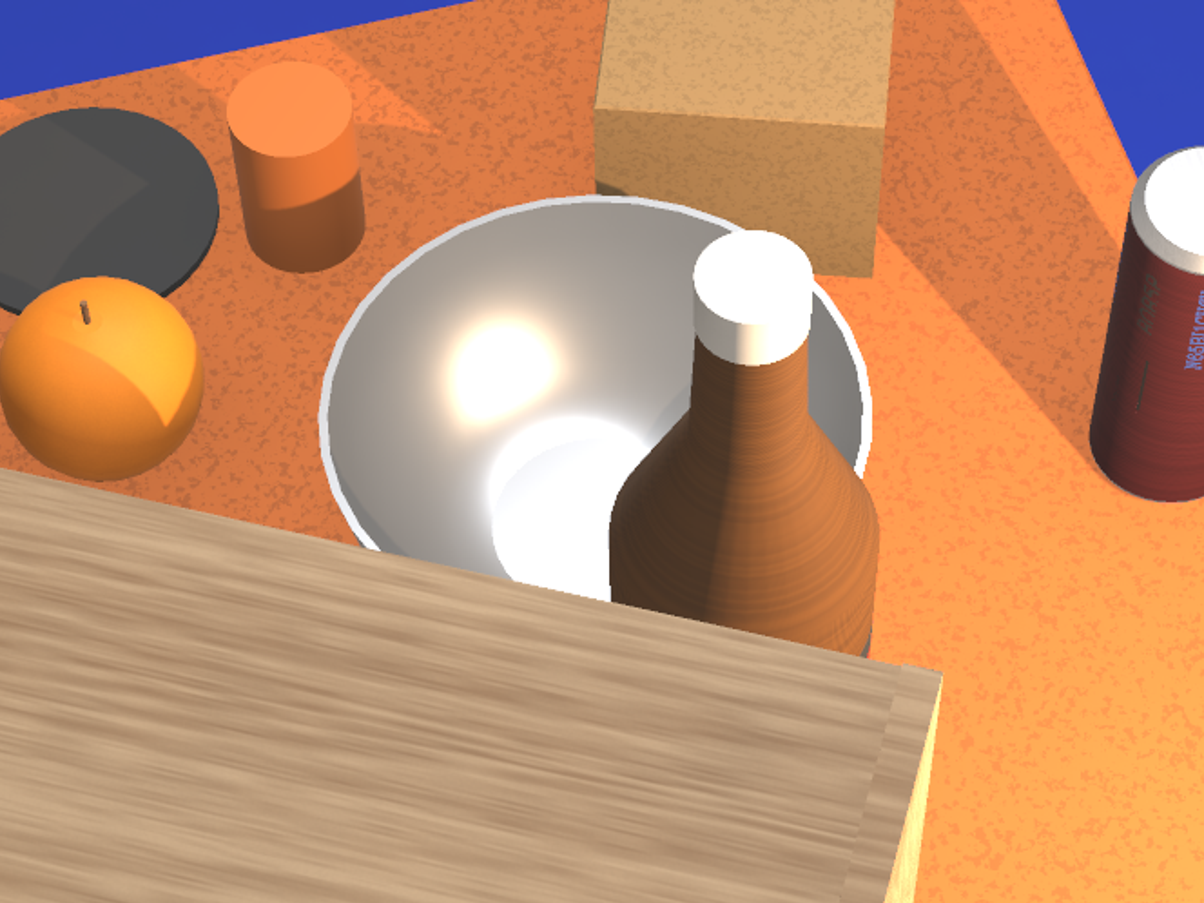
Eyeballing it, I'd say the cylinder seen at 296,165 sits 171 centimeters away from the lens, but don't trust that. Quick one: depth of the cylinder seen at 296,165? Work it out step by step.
Real size ≈ 4.3 cm
Edge pixels: (238, 176), (358, 157)
Size in the image = √((358 − 238)² + (176 − 157)²) = 121 px
Focal length ≈ 3430 px
Distance = focal length × real size ÷ size in the image = 3430 × 4.3 ÷ 121 = 121.9 cm
